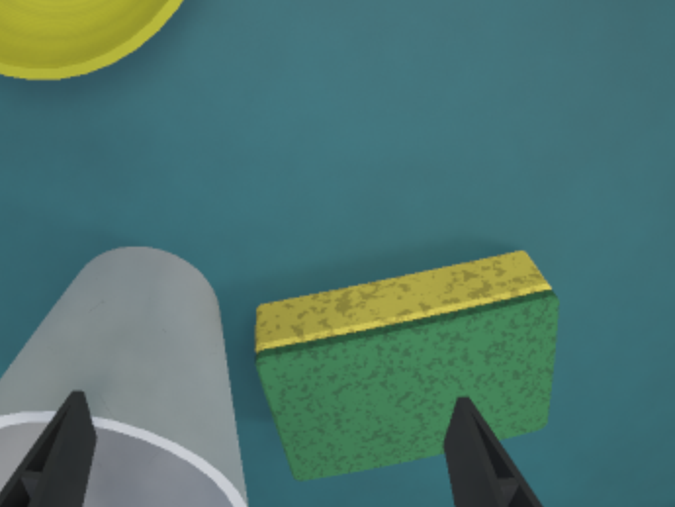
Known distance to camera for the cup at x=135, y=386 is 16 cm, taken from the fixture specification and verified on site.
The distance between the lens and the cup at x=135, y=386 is 16 cm.
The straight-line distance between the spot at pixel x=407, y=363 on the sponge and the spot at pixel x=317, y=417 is 5 cm.
